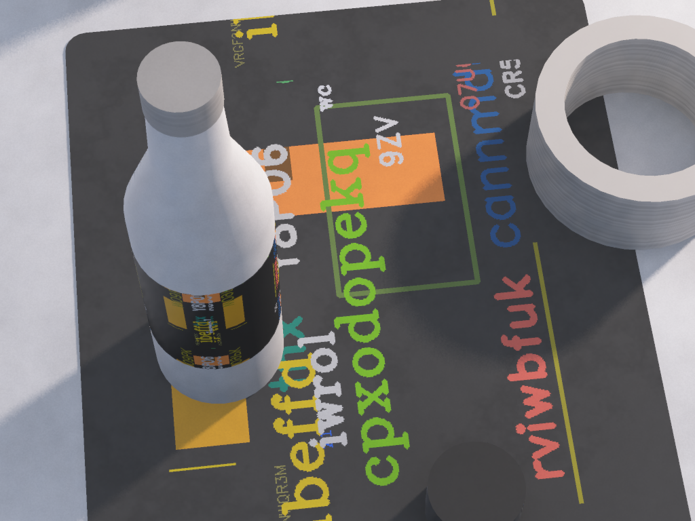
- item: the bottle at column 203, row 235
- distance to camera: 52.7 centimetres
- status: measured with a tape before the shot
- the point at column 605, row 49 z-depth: 65.8 centimetres
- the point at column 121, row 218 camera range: 66.3 centimetres
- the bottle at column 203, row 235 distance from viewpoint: 52.7 centimetres
